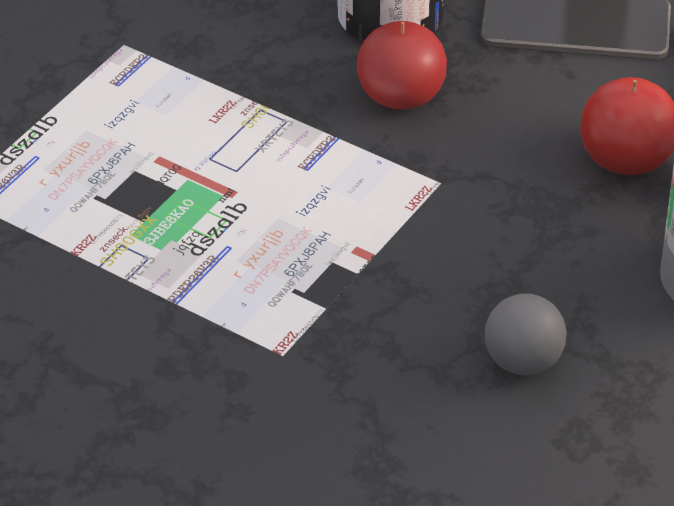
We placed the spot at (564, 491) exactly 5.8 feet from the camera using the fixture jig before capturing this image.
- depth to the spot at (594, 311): 6.2 feet
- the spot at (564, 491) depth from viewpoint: 5.8 feet
